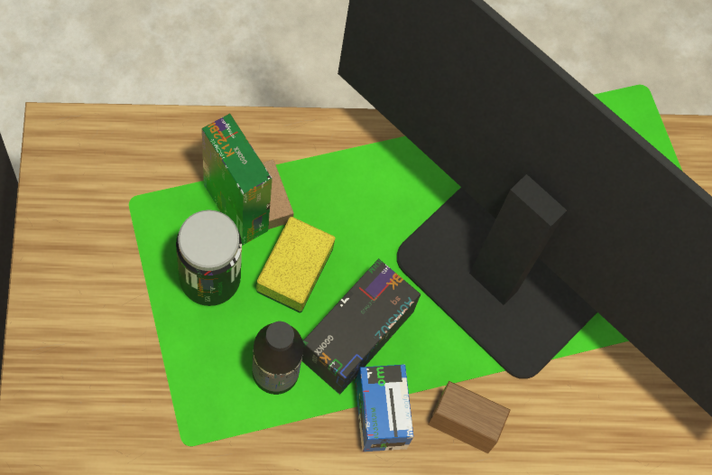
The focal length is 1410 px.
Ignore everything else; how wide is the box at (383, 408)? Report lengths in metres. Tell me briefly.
About 0.06 meters across.

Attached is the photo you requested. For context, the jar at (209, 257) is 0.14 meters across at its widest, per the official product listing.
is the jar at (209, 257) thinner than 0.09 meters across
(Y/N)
N

